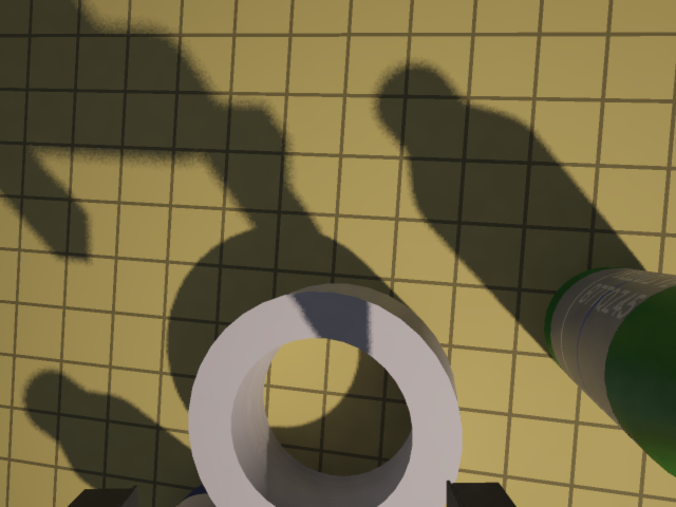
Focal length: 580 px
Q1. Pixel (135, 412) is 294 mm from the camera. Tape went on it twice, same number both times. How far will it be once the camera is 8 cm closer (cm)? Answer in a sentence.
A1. It works out to 21.4 cm.

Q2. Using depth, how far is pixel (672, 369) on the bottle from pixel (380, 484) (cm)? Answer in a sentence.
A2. From pixel (672, 369) on the bottle to pixel (380, 484) it is 14.4 cm.

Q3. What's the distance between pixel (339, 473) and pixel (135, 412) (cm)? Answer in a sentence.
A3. Between pixel (339, 473) and pixel (135, 412), the distance is 10.9 cm.

